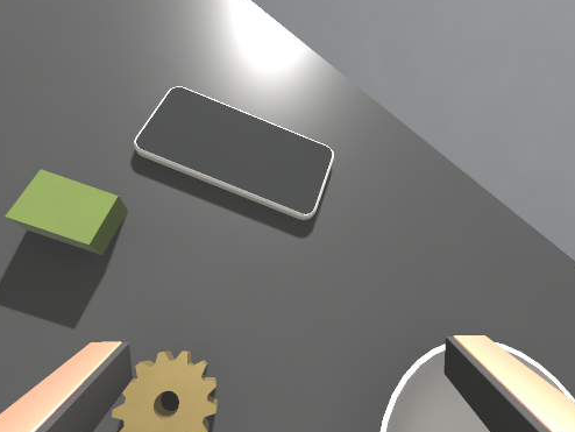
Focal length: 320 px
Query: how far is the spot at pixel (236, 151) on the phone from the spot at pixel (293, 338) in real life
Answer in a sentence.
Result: Going straight from the spot at pixel (236, 151) on the phone to the spot at pixel (293, 338) covers 140 mm.
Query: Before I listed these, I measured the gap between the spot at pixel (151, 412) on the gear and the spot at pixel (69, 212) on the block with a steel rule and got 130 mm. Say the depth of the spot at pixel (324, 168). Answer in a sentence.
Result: In camera coordinates, the spot at pixel (324, 168) has a depth of 267 mm.
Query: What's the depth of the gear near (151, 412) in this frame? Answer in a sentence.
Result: The distance between the lens and the gear near (151, 412) is 168 mm.
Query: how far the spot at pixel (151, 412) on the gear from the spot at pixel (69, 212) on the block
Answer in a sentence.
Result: Between the spot at pixel (151, 412) on the gear and the spot at pixel (69, 212) on the block, the distance is 130 mm.
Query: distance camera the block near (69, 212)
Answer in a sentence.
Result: The range from the camera to the block near (69, 212) is 199 mm.
